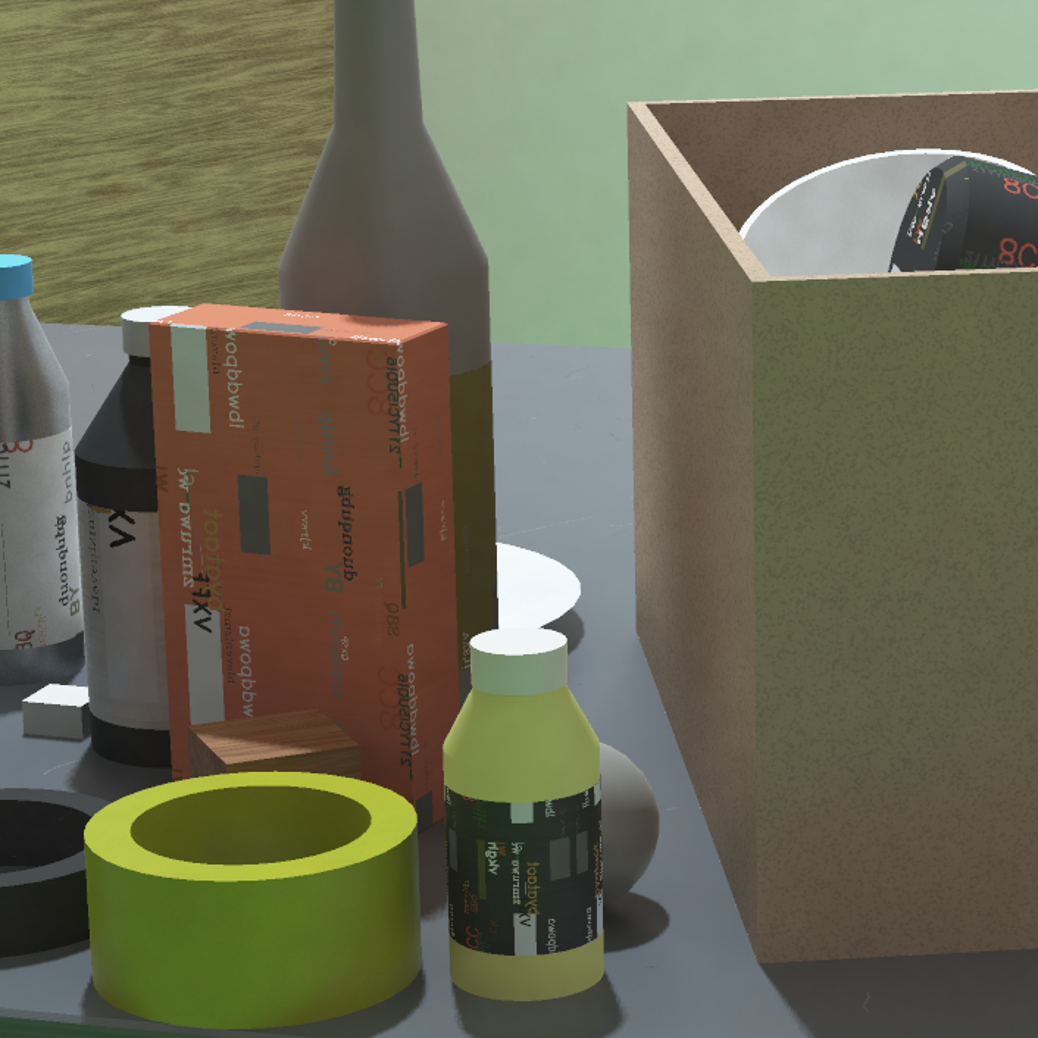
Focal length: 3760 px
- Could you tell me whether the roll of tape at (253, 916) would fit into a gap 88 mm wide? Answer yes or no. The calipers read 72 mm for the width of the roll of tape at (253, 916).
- yes
